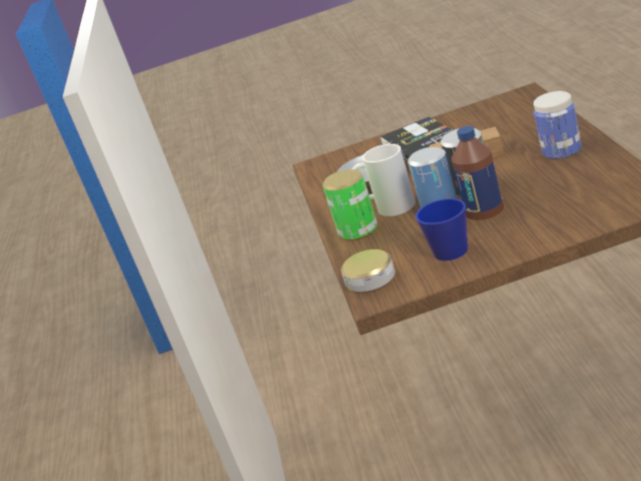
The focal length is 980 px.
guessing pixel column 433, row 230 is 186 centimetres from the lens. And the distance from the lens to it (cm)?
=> 156
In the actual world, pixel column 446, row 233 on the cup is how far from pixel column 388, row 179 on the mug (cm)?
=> 24
